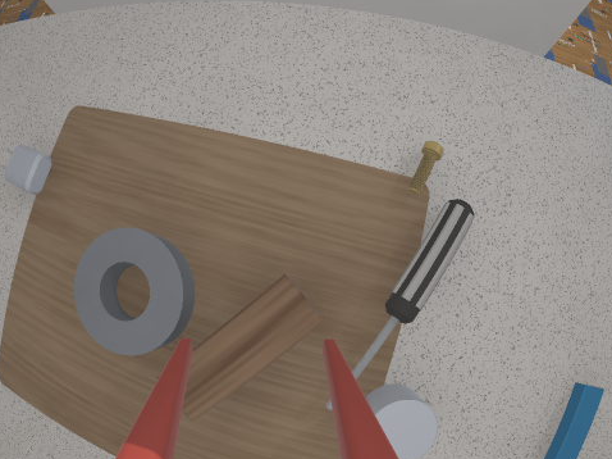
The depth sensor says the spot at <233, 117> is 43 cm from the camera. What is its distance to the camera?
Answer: 43 cm
